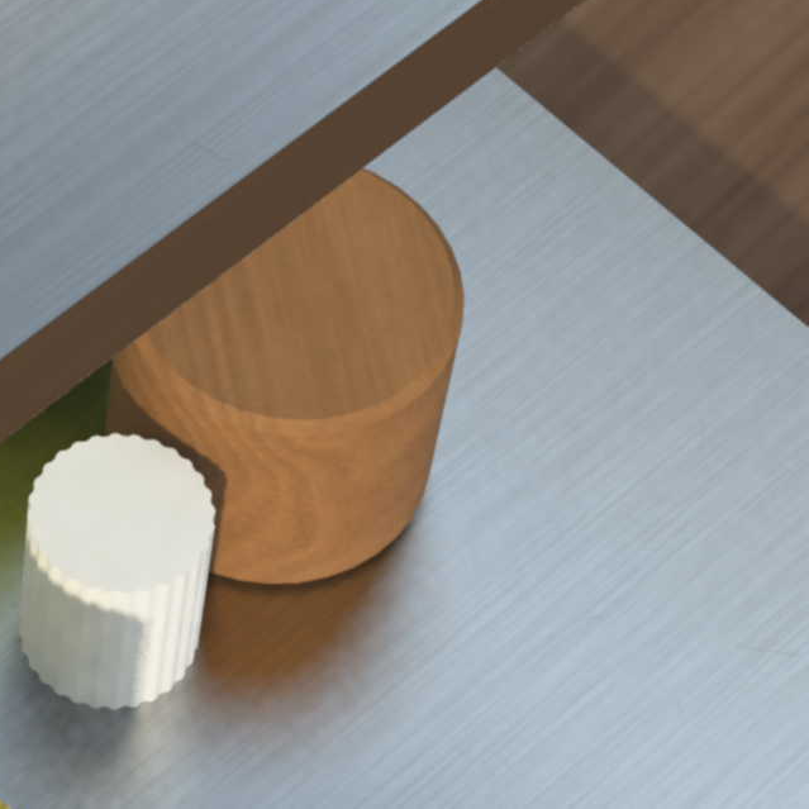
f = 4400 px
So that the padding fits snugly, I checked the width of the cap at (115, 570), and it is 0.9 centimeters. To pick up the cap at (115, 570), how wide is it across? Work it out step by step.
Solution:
Physical size = 0.9 cm, as given
So the width is 0.9 cm.
